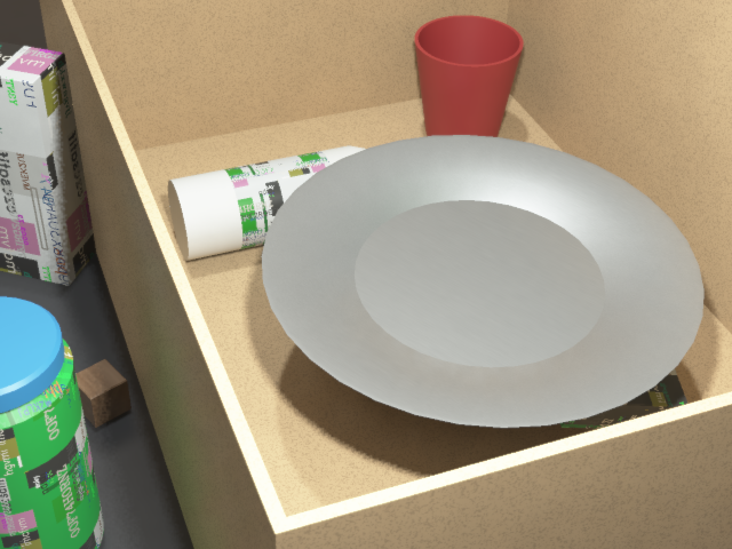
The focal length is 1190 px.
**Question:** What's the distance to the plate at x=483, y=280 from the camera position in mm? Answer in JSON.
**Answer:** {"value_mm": 724}

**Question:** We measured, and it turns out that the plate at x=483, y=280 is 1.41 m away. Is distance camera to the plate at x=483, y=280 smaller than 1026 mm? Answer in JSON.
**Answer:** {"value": false}

